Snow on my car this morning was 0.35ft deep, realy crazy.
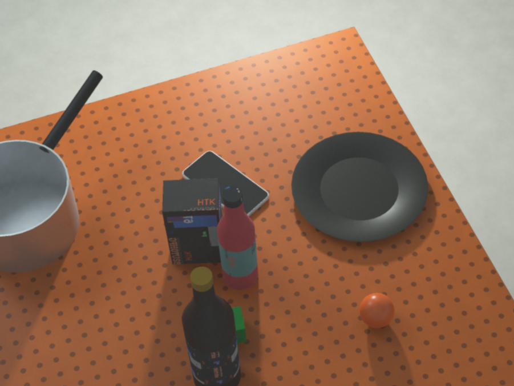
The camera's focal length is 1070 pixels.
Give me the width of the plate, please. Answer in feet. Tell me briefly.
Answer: 0.8ft or so.
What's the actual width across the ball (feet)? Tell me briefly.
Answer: 0.2ft, roughly.
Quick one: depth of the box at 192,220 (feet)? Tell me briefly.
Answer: Roughly 5.6ft.
